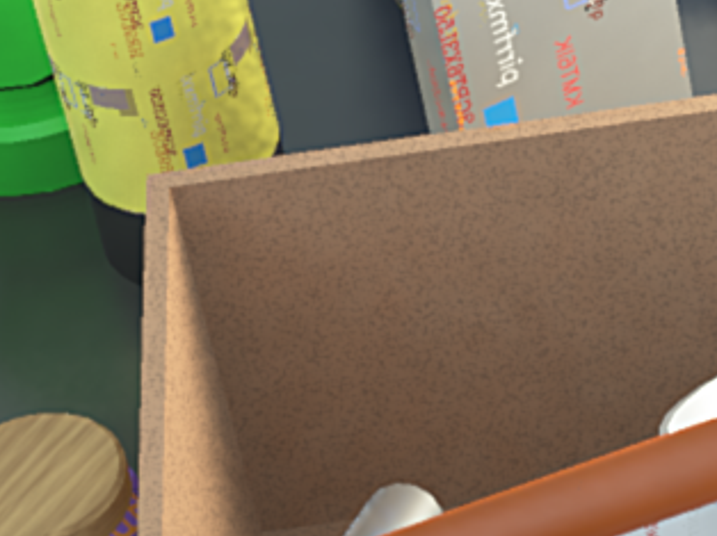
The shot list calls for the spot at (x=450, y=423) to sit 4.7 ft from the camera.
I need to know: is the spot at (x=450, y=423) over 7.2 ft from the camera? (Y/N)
N
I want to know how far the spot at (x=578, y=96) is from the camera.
6.3 ft
